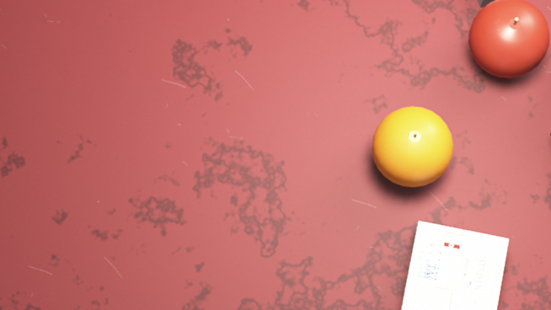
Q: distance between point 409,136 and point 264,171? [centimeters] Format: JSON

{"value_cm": 13.3}

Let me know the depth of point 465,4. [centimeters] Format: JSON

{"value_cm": 96.8}

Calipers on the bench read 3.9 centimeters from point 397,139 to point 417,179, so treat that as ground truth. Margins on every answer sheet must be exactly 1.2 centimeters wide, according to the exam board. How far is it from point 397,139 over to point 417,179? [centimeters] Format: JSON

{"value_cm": 3.9}

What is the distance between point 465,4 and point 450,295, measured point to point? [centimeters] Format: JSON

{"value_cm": 28}

